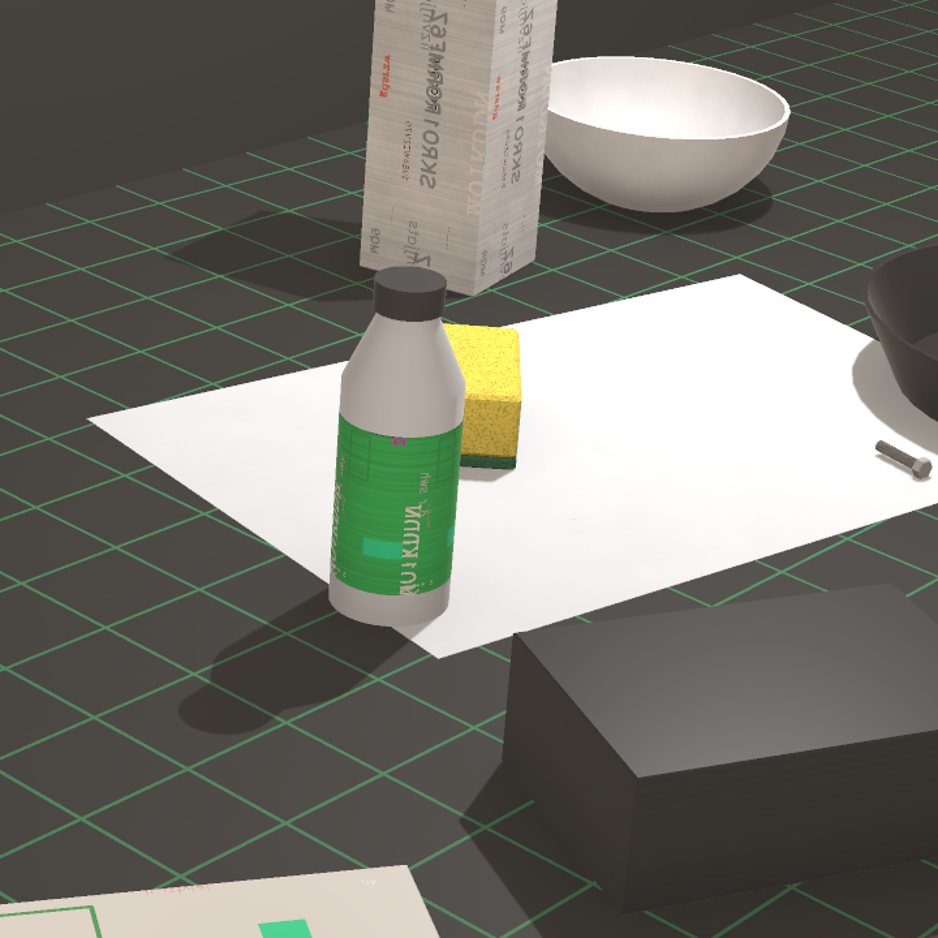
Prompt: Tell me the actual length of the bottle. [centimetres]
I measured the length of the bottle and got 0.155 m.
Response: 15.5 centimetres

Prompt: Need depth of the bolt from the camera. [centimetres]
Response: approx. 141.5 centimetres

